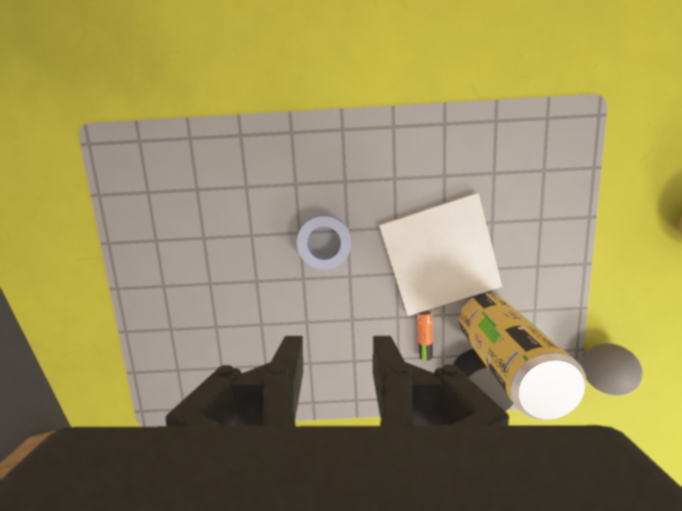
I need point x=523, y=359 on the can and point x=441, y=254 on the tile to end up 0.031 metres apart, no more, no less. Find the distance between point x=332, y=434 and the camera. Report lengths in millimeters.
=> 77 millimetres.
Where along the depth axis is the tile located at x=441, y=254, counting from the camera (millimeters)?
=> 381 millimetres.
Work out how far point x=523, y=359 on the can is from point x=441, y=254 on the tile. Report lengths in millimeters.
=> 130 millimetres.
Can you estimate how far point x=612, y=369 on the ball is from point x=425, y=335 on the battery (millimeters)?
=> 175 millimetres.
